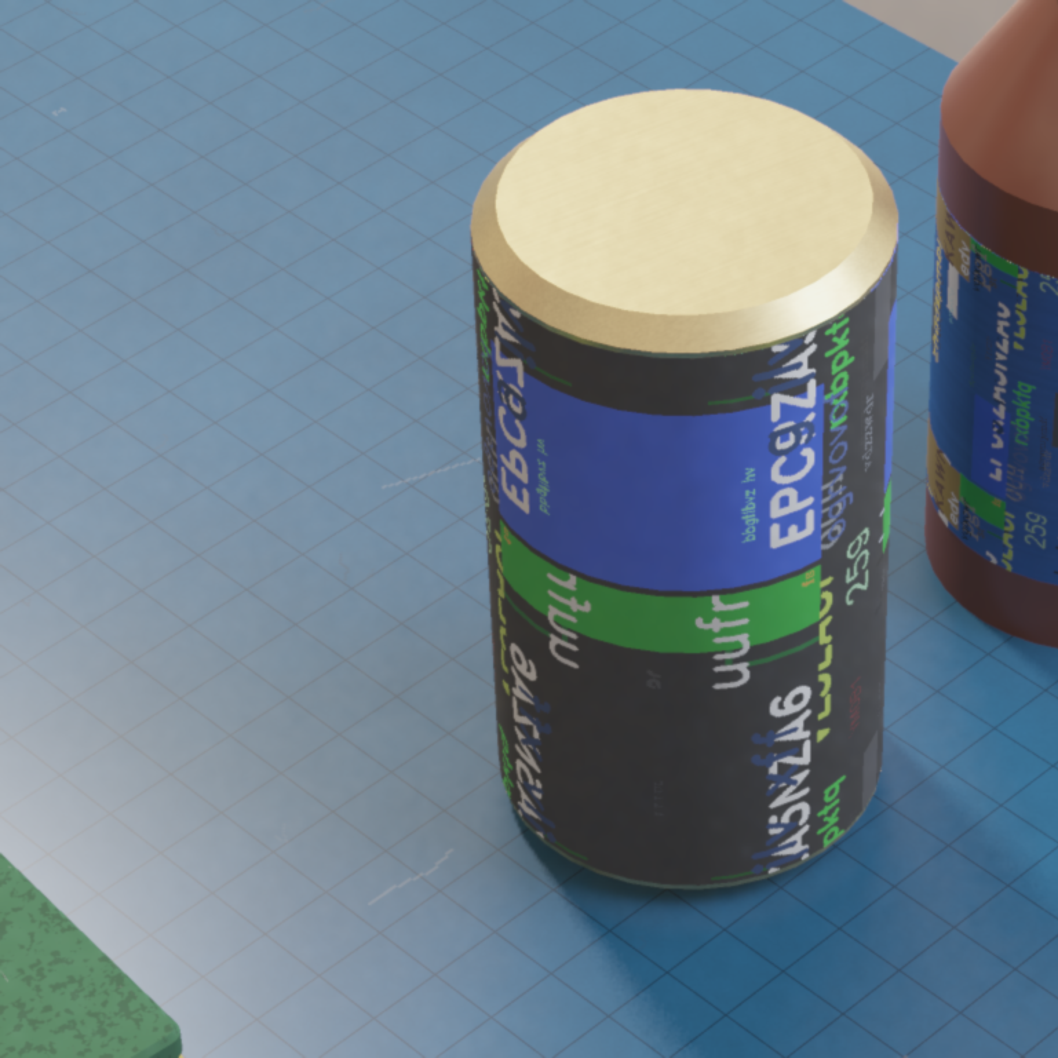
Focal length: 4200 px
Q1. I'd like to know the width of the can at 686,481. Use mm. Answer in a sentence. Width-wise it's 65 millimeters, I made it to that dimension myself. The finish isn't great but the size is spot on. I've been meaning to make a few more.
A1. The width across the can at 686,481 works out to 65 millimeters.

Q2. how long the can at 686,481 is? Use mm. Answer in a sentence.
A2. The true length of the can at 686,481, not its pixel size, is 133 millimeters.

